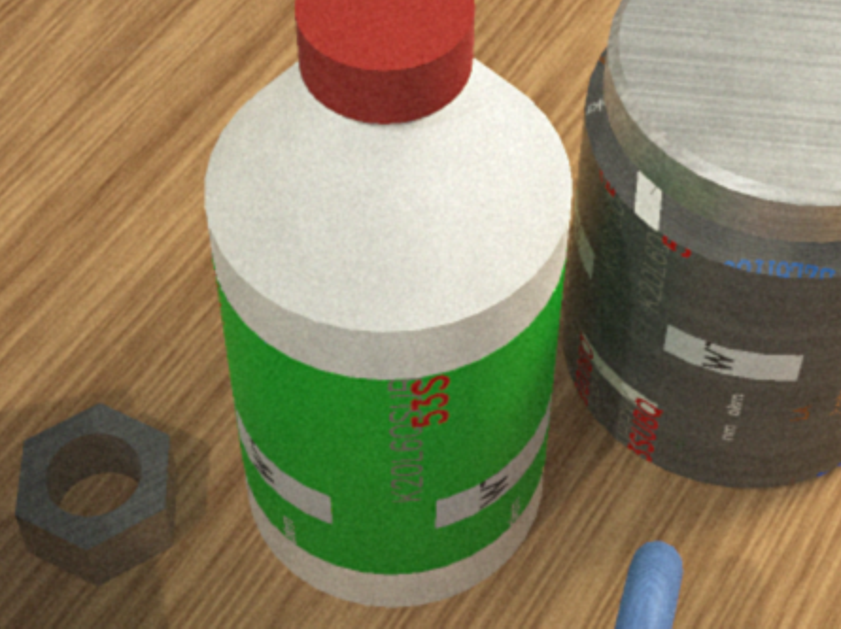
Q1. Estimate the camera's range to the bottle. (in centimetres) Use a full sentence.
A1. The distance between the lens and the bottle is 30.6 cm.

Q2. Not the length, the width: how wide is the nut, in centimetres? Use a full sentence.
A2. Measured across, the nut comes to 3.6 cm.

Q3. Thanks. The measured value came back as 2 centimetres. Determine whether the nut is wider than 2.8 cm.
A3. no

